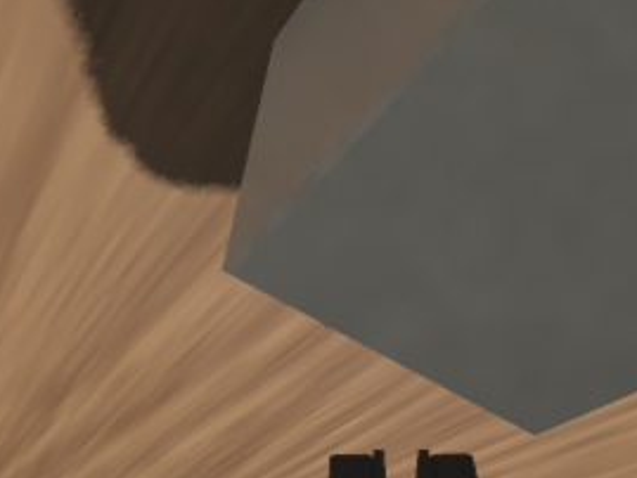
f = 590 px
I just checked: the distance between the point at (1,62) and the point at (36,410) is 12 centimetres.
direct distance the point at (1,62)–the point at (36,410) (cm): 12
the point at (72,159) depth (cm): 12
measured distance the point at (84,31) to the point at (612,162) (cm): 8
